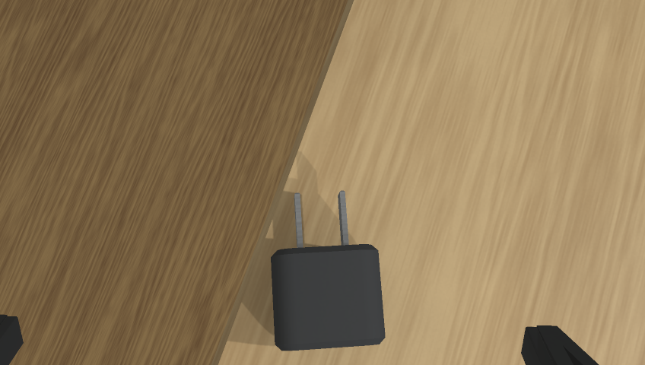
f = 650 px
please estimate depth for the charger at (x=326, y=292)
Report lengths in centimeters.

16.8 cm

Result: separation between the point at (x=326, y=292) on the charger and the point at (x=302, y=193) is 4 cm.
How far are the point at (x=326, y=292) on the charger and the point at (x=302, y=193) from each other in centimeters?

4 cm

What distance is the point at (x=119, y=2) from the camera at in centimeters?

88.8 cm

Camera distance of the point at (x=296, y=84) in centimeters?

88.1 cm

